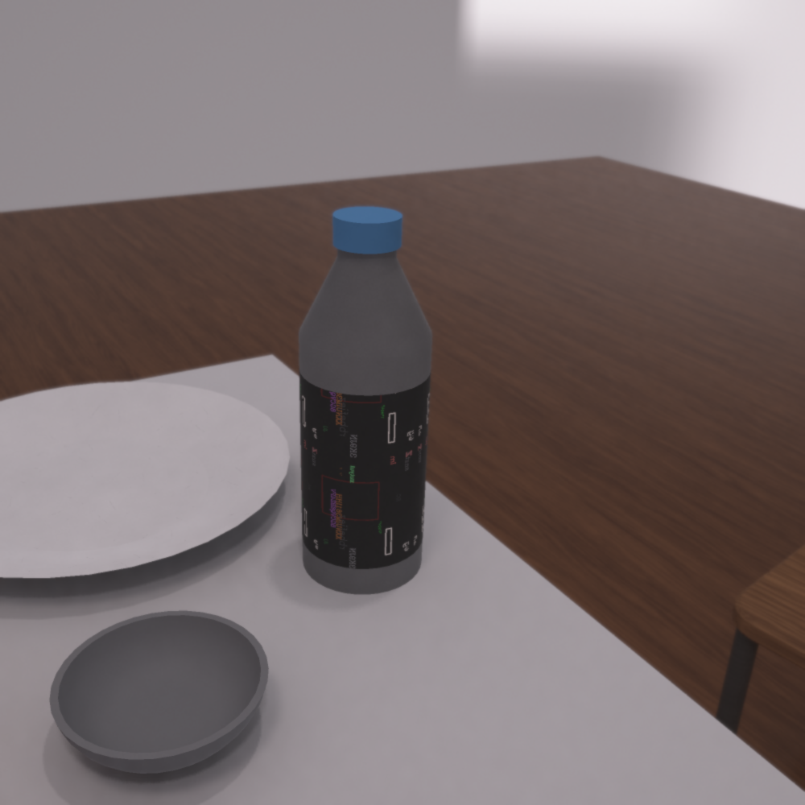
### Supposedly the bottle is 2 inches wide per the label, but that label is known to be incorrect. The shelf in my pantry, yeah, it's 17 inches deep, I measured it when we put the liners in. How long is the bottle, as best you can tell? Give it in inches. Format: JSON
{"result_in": 7.2}

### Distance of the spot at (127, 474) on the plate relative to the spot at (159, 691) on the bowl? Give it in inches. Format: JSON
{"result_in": 7.2}

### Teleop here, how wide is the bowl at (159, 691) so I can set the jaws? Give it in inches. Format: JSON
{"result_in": 3.1}

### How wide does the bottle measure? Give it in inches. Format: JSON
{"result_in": 2.3}

